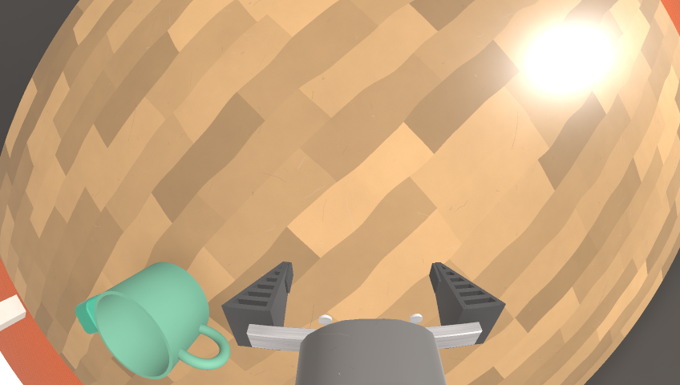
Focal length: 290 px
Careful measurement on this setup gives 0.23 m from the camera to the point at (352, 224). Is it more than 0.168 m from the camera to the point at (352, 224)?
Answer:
yes
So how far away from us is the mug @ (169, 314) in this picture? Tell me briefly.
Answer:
That's 0.18 m.
